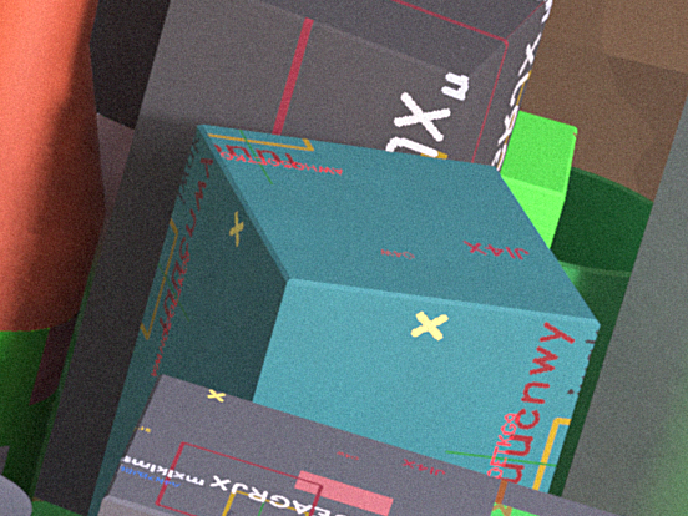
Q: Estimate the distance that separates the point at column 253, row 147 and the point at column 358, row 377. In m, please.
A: 0.07
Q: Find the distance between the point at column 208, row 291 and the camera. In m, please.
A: 1.3
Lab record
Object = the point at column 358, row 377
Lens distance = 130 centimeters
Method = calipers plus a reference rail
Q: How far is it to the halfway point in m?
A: 0.65
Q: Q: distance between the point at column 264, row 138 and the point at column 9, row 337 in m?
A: 0.12
